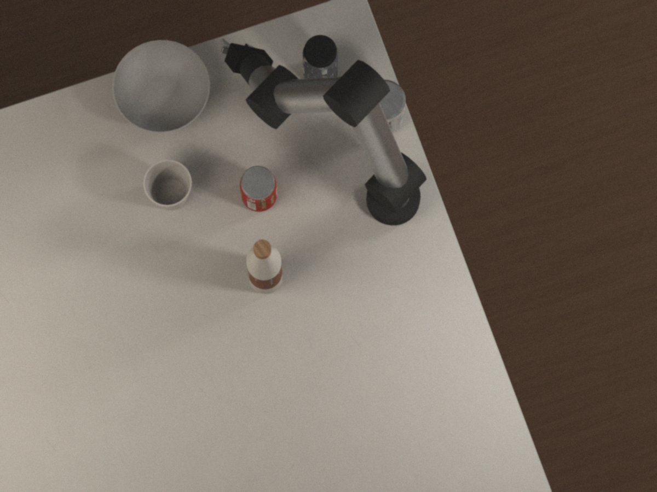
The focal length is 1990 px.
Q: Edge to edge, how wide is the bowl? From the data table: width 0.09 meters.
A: 0.09 meters
